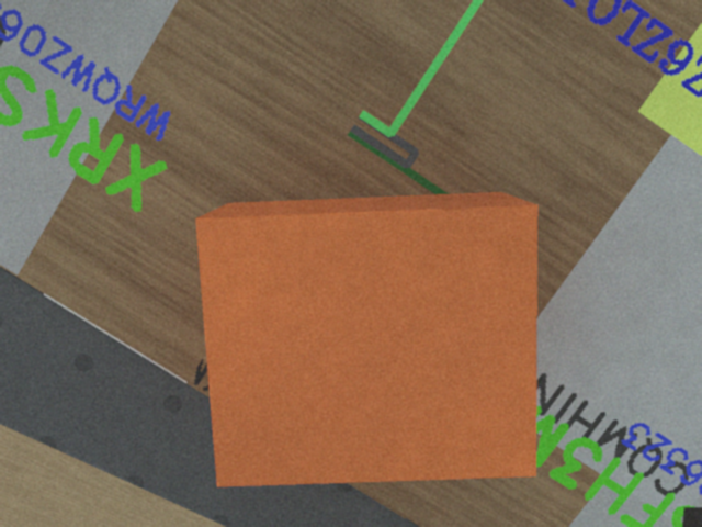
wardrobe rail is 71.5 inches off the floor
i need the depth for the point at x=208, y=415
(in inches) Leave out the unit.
6.8
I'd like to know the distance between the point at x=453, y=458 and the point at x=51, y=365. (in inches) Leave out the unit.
4
